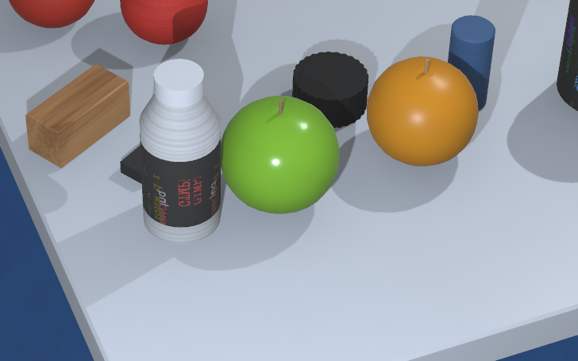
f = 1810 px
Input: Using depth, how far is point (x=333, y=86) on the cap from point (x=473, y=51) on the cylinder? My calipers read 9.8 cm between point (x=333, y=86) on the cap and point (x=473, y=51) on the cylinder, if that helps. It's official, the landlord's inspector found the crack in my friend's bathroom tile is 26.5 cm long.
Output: Straight-line distance, point (x=333, y=86) on the cap to point (x=473, y=51) on the cylinder: 9.8 cm.
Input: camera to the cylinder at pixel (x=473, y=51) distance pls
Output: The cylinder at pixel (x=473, y=51) sits 121.4 cm from the camera.
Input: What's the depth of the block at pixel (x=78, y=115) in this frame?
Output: The block at pixel (x=78, y=115) has a depth from the camera of 119.2 cm.
